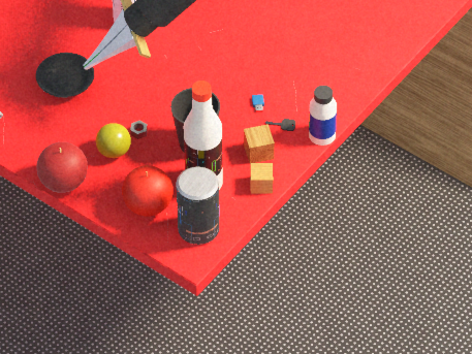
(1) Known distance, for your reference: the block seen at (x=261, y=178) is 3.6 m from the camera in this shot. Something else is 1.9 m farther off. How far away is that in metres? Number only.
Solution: 5.5
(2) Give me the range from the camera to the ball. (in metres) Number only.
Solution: 3.63
